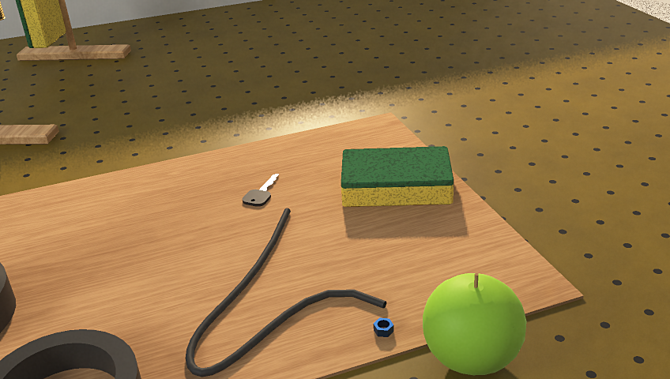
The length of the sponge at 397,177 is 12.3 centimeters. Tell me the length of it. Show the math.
True span ~ 12.3 cm (as stated)
Answer: 12.3 cm
